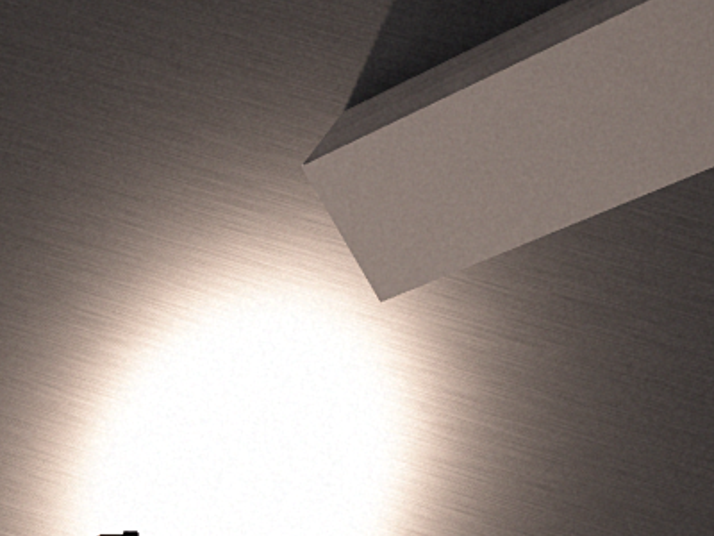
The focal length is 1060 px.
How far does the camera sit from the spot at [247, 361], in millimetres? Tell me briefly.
The spot at [247, 361] sits 249 millimetres from the camera.

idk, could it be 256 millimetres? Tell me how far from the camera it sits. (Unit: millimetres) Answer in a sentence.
The camera is separated from the spot at [247, 361] by 249 millimetres.

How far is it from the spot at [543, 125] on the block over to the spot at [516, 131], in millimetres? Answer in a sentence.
The 3D distance between the spot at [543, 125] on the block and the spot at [516, 131] comes to 5 millimetres.

